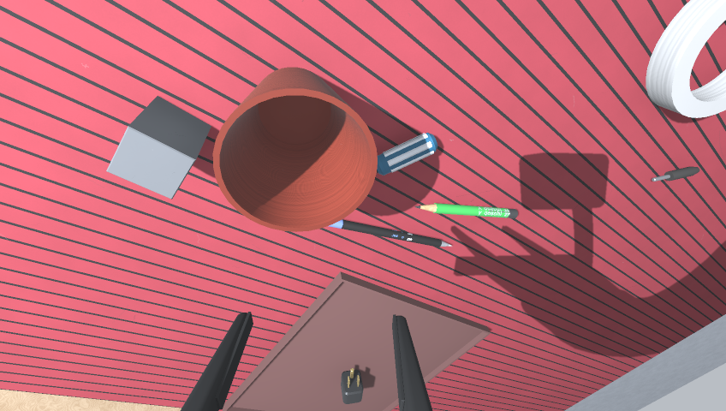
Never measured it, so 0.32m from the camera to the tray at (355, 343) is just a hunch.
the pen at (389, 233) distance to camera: 0.32m
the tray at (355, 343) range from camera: 0.426m
